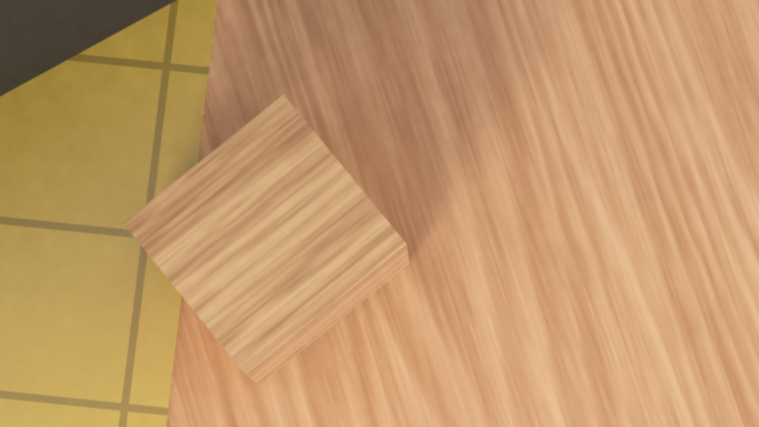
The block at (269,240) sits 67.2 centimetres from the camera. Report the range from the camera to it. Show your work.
Depth = 67.2 cm (as stated)
There's nothing to calculate: the depth is 67.2 cm.
